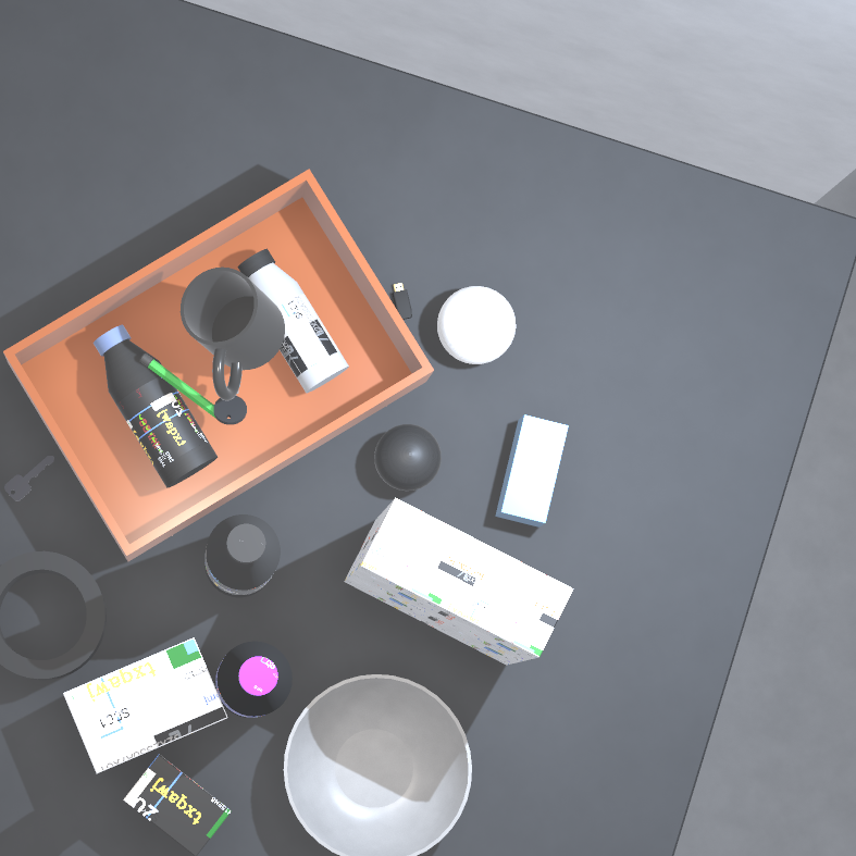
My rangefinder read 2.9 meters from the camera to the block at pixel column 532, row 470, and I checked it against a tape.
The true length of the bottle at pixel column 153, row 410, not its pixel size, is 0.18 meters.
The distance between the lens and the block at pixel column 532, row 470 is 2.9 meters.
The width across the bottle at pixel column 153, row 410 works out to 0.06 meters.
